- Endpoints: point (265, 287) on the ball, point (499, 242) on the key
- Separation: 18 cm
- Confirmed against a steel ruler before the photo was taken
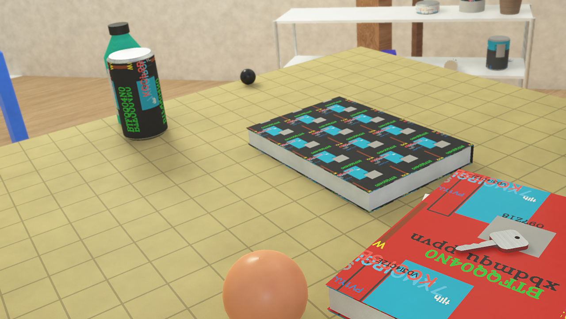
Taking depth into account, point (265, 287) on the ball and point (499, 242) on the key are 18 cm apart.
